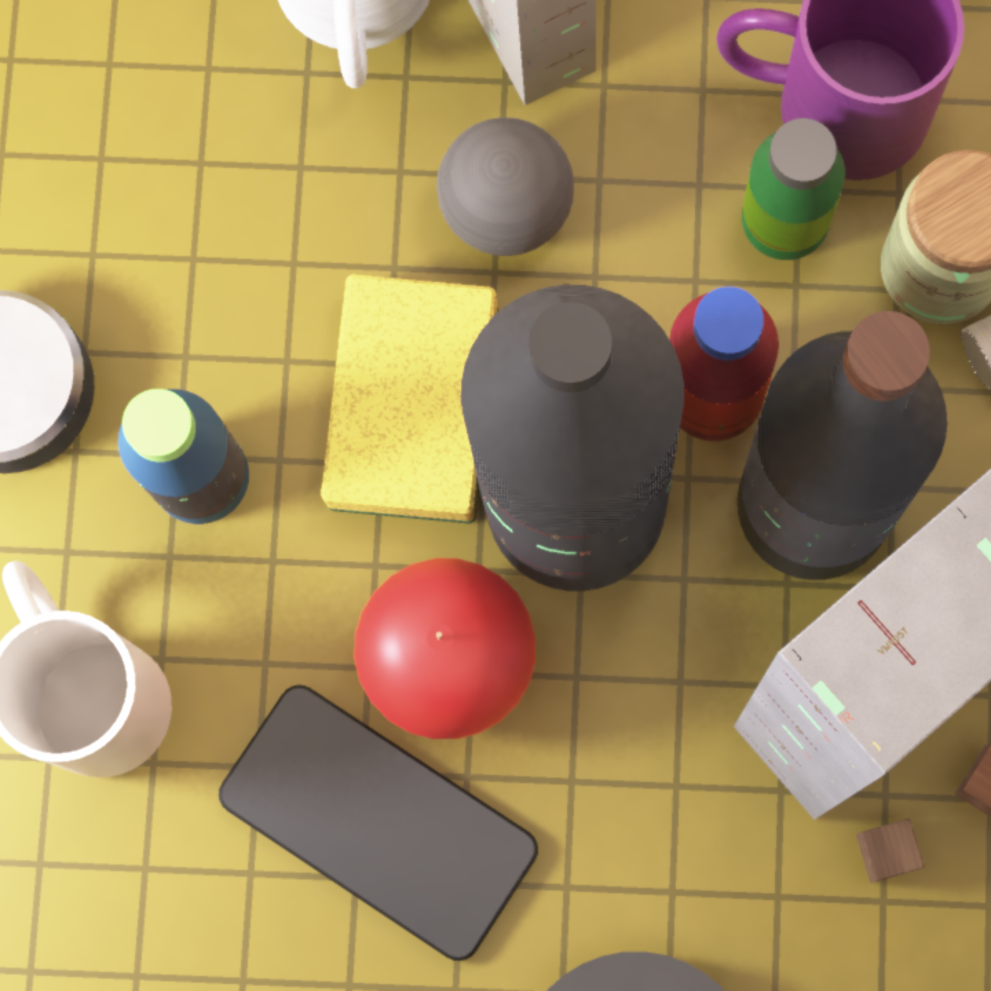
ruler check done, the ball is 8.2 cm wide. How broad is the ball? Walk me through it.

Real size ≈ 8.2 cm (given)
So the width is 8.2 cm.
